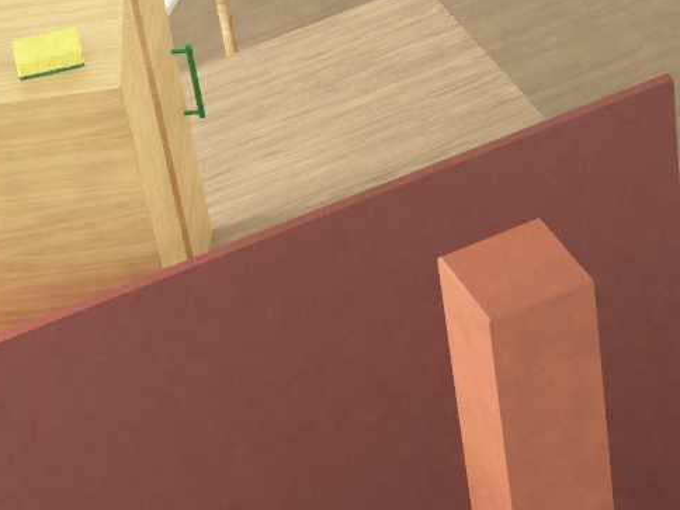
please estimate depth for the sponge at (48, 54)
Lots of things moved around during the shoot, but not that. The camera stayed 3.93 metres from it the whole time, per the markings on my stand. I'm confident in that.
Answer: 3.93 metres.
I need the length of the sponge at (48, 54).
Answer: 0.1 metres.
